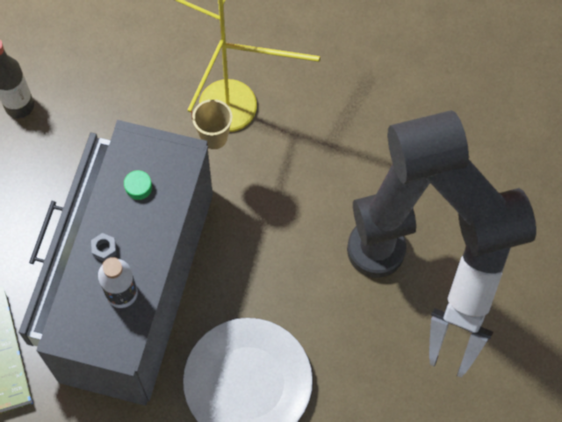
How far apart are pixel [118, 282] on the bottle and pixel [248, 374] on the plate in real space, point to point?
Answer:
That's roughly 1.2 ft.
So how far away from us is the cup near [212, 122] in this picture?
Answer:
Its depth is about 6.8 ft.
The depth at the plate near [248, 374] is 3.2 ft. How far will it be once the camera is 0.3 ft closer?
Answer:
Going by the figure you gave, it's 2.9 ft.
